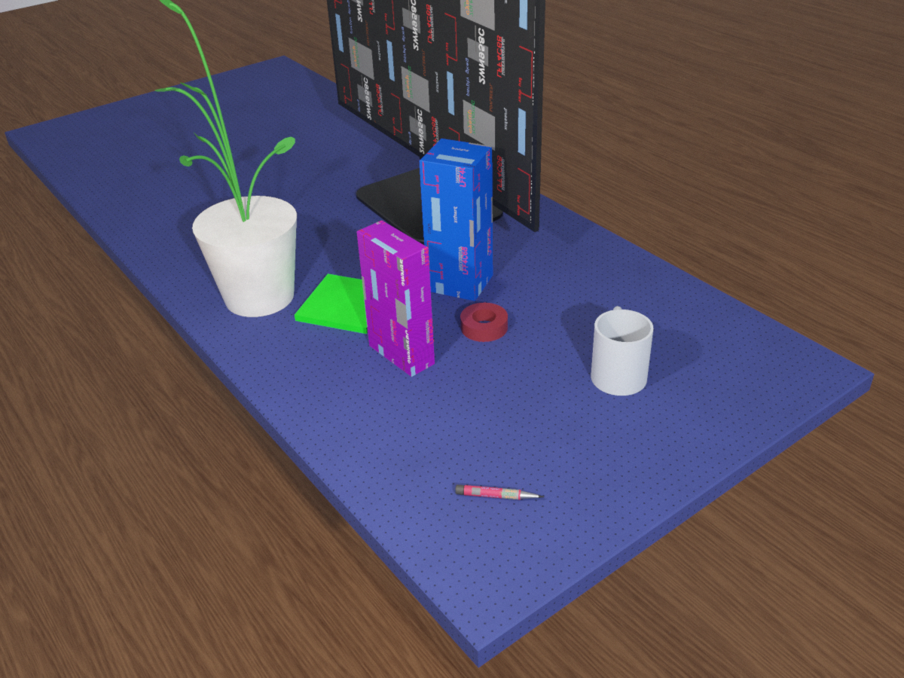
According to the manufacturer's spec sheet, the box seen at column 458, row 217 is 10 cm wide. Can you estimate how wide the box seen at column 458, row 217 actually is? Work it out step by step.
Actual size = 10.0 cm (from the question)
There's nothing to calculate: the width is 10.0 cm.
